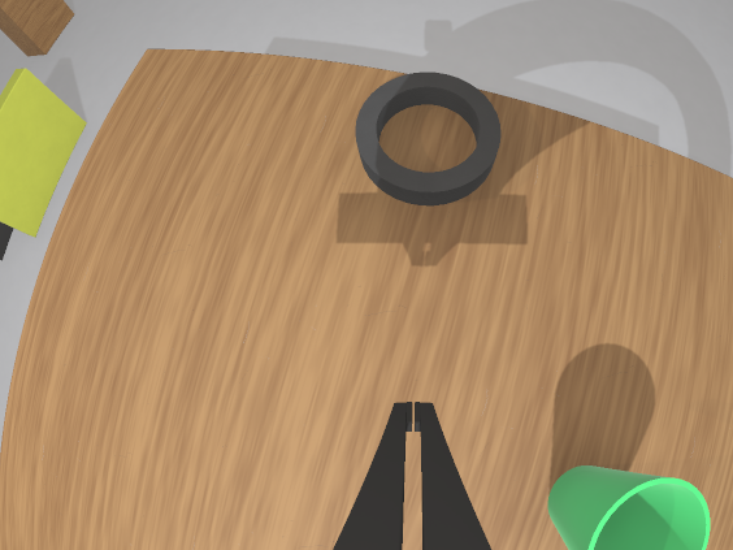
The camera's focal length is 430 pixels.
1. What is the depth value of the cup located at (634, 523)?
Its depth is about 0.204 meters.
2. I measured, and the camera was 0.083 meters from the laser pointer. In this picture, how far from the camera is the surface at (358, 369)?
The depth is 0.288 meters.
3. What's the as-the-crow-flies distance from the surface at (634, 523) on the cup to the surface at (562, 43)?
My estimate is 1.373 meters.
